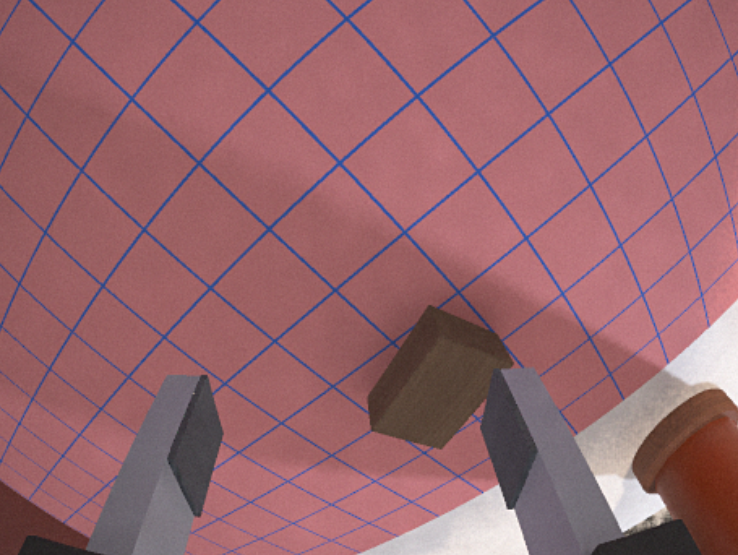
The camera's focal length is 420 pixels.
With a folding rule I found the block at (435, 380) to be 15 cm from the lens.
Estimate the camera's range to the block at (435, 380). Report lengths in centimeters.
15
